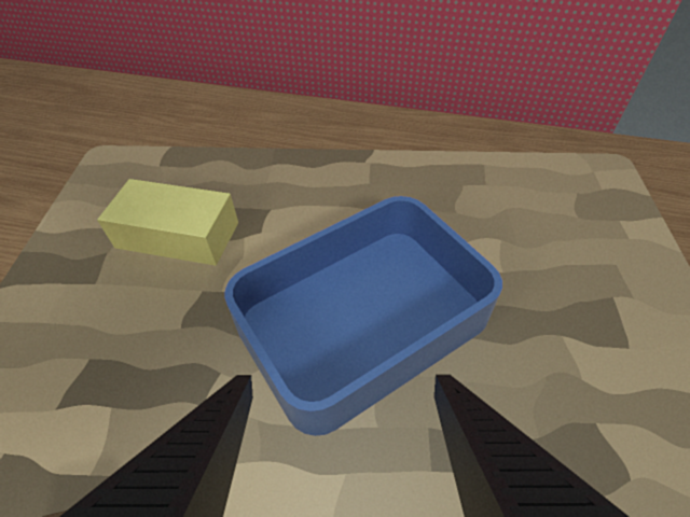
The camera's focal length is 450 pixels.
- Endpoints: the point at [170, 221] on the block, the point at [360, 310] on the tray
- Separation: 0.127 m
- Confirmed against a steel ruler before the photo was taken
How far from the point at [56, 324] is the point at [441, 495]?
0.228 m.
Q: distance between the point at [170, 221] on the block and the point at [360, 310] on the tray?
0.127 m.
